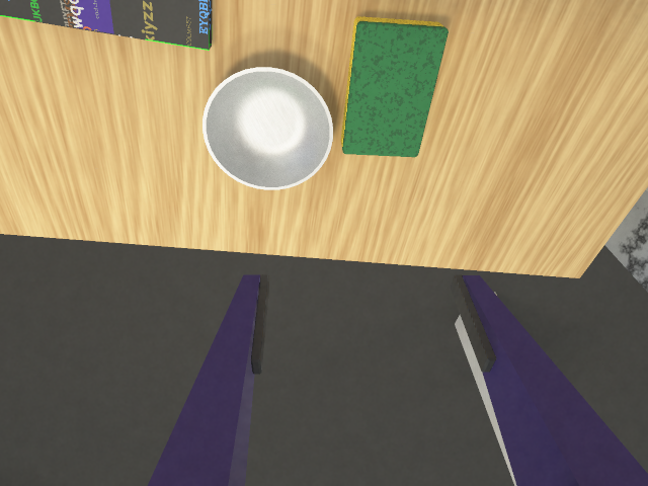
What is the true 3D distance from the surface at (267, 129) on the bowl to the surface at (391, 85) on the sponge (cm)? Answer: 11.8 centimetres
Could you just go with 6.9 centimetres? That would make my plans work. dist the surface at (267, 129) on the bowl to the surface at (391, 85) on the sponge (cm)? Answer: 11.8 centimetres
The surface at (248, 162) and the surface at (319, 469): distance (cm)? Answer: 265.1 centimetres
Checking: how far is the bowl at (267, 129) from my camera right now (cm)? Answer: 38 centimetres
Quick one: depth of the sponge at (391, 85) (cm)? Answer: 34.1 centimetres
